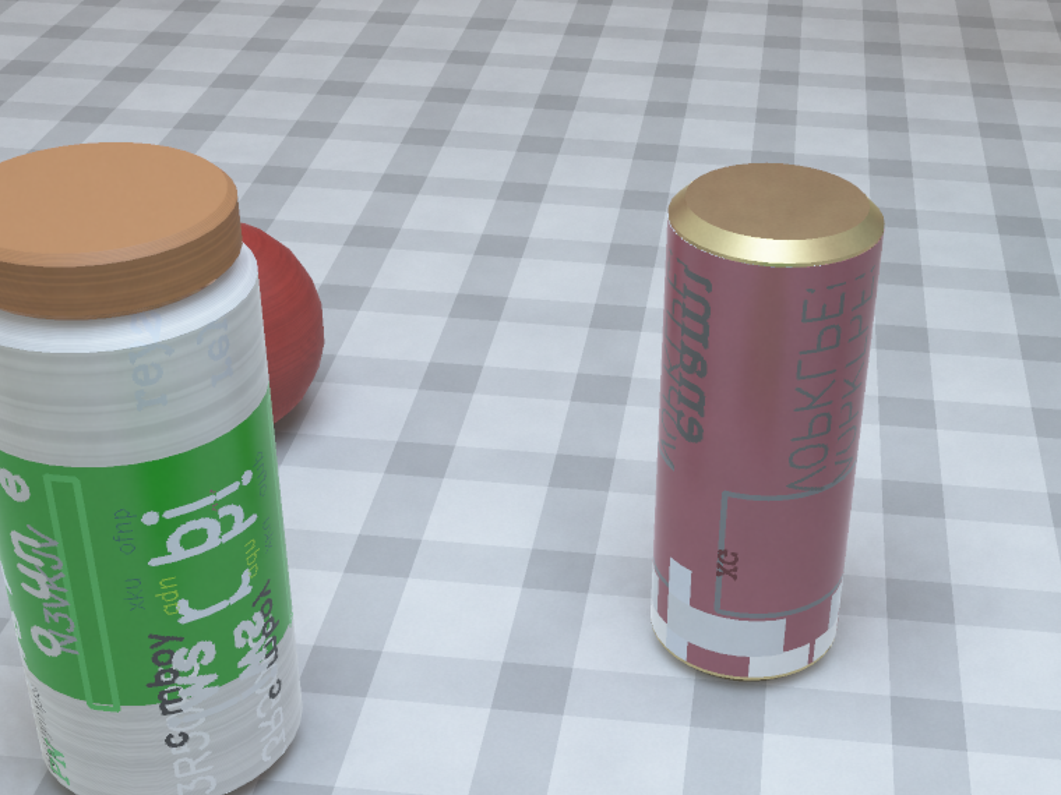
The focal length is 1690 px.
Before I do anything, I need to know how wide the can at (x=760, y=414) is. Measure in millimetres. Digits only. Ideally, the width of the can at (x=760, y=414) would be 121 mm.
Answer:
51
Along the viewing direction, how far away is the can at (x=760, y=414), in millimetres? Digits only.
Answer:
413
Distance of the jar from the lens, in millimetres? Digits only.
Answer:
357
